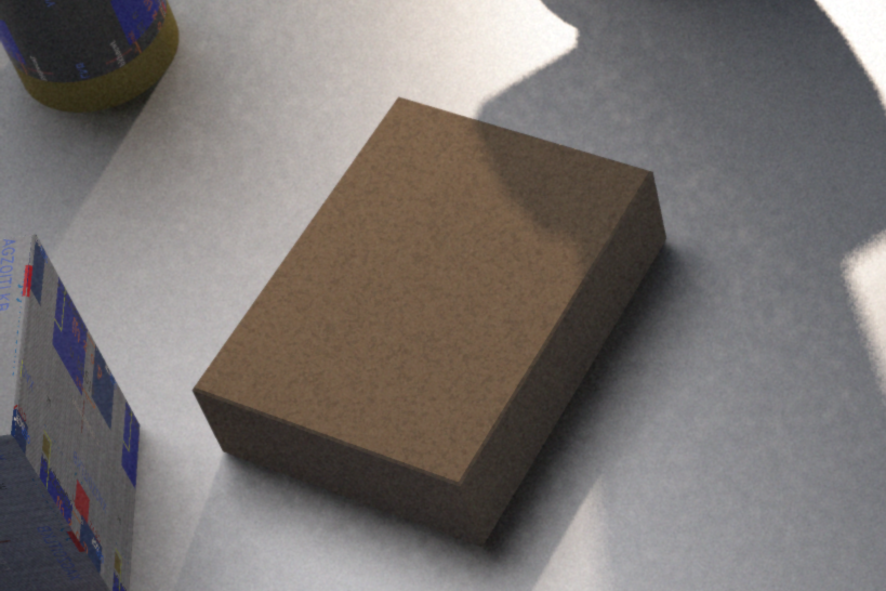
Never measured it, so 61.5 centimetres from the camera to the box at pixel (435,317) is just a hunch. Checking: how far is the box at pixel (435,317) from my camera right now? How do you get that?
True size: about 9.5 cm
Edge pixels: (304, 231), (573, 392)
Size in pixels = sqrt((573 - 304)^2 + (392 - 231)^2) = 313 px
Focal length: about 2350 px
Distance = focal length * true size / size in pixels = 2350 * 9.5 / 313 = 71.3 cm
